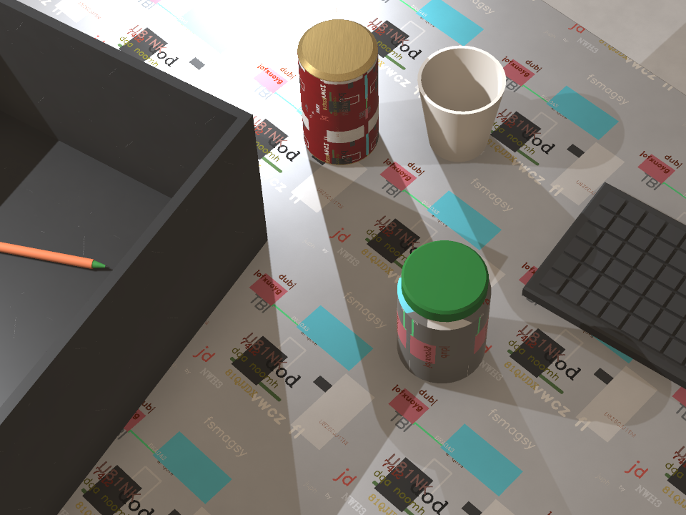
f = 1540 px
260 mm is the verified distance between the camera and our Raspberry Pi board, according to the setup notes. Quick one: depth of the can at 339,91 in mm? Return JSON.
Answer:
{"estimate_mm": 1251}
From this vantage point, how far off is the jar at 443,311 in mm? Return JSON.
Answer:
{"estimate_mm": 1131}
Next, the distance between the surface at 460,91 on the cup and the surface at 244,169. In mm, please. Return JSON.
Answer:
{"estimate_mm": 246}
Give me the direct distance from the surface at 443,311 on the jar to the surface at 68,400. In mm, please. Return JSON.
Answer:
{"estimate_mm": 278}
